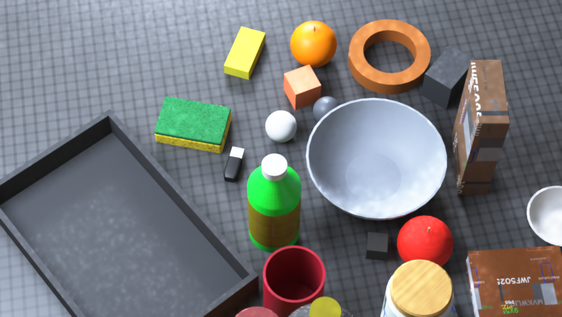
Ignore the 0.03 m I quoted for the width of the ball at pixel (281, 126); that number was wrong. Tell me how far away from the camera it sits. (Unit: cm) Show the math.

True size: about 4.2 cm
Edges: (270, 137), (292, 115)
Size in the image = sqrt((292 - 270)^2 + (137 - 115)^2) = 31 px
Focal length: about 1090 px
Depth = focal length * true size / size in the image = 1090 * 4.2 / 31 = 147.7 cm
